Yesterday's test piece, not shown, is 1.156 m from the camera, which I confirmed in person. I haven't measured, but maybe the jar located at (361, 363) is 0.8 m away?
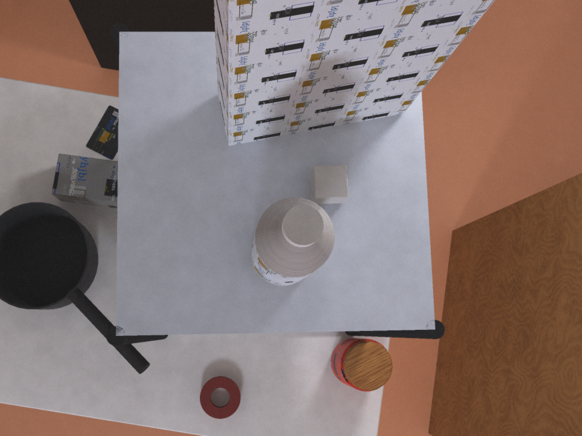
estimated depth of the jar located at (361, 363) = 1.08 m
